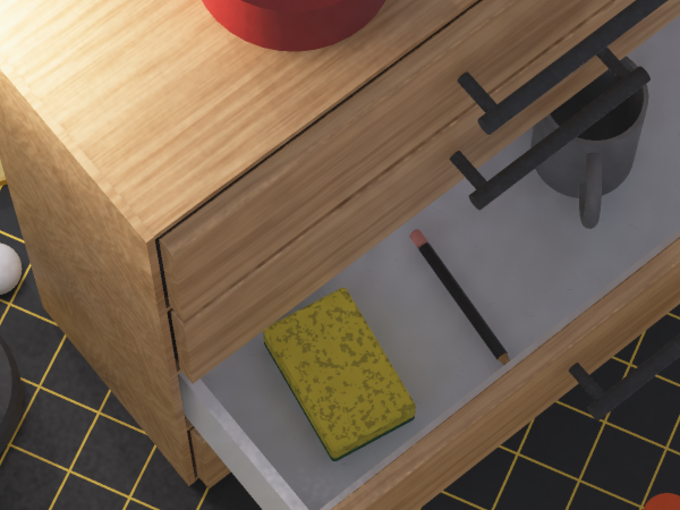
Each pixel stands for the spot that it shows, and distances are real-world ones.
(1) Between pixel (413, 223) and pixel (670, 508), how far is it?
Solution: 0.3 m
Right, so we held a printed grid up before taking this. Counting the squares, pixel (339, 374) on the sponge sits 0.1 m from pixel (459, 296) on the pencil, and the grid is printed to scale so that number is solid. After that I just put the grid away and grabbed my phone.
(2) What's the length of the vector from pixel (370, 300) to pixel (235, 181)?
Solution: 0.3 m
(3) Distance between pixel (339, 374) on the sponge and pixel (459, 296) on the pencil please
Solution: 0.1 m
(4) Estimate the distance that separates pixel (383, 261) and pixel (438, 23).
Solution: 0.3 m
